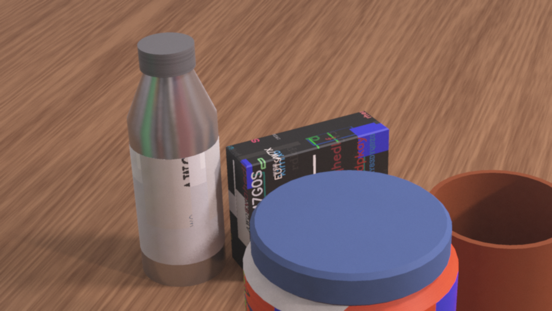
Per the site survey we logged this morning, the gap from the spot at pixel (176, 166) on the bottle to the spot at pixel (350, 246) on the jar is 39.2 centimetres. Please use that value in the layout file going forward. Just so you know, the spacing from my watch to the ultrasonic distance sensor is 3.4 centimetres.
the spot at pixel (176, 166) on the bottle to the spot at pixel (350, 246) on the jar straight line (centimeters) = 39.2
